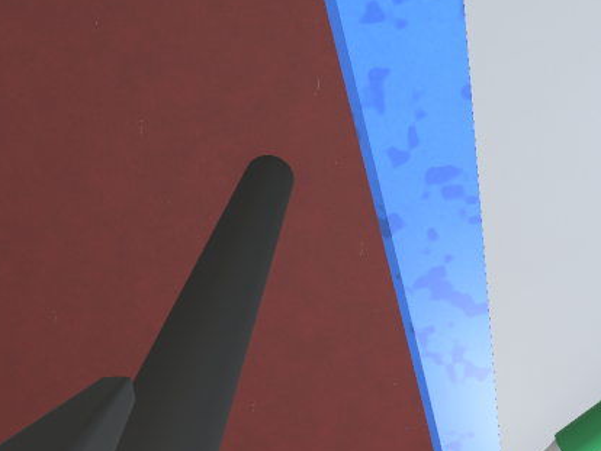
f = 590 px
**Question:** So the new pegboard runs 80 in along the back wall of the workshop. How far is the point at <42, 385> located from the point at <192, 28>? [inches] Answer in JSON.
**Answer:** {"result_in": 32.8}

